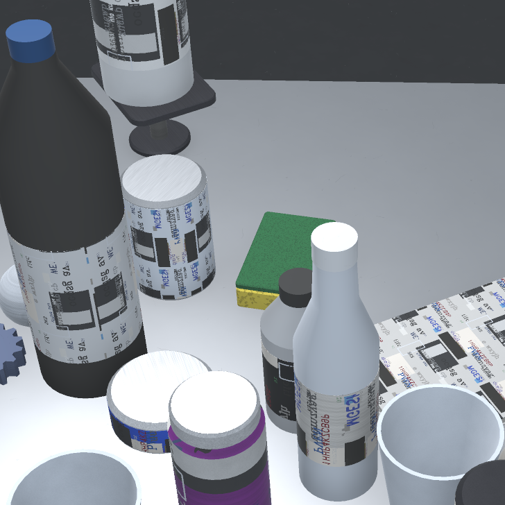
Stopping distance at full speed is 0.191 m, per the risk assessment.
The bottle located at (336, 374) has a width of 0.058 m.
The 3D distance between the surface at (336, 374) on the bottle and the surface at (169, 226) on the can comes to 0.265 m.
